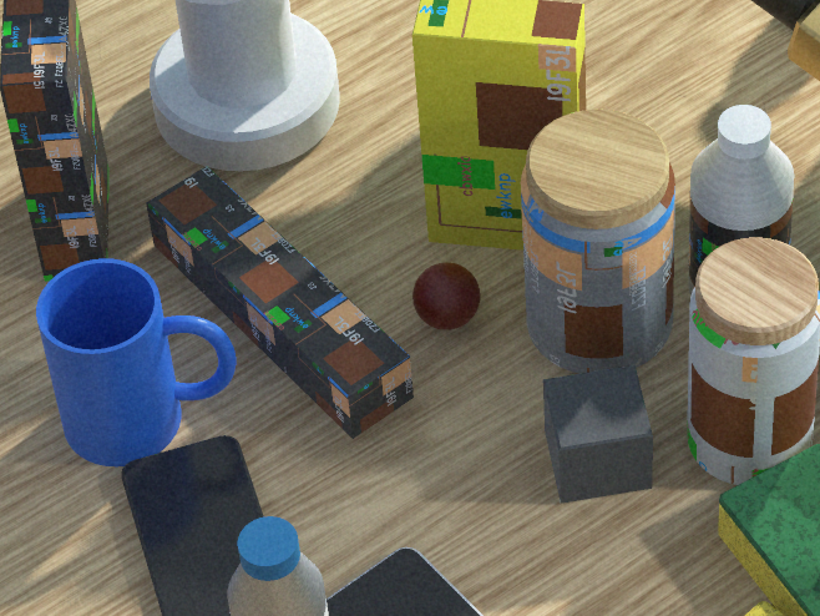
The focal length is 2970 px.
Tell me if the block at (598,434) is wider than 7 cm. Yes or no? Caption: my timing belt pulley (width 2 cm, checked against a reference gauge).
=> No
